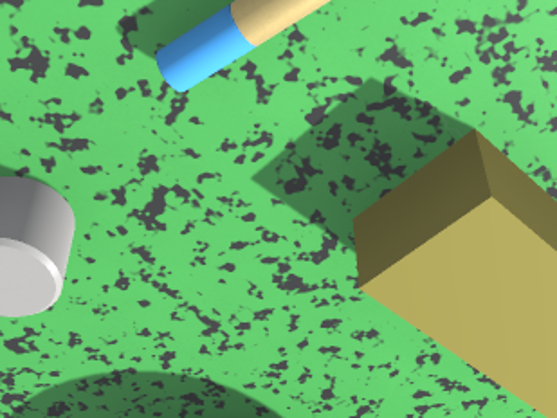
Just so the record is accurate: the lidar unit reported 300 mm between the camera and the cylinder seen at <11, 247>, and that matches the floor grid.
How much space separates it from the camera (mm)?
300

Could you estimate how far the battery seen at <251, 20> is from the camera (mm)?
270

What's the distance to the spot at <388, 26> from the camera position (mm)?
286

